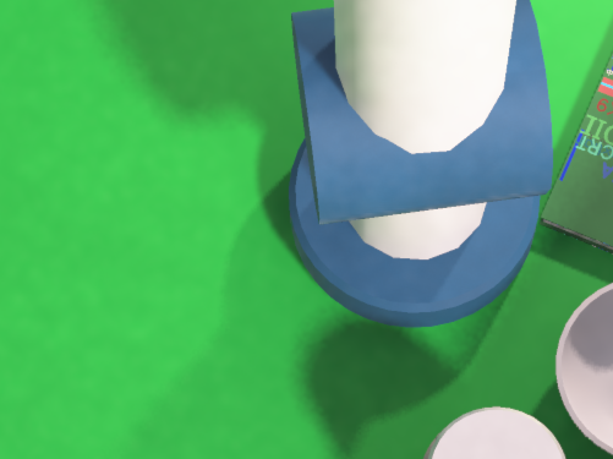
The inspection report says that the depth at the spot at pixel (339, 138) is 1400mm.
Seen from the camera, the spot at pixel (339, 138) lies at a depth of 1400mm.
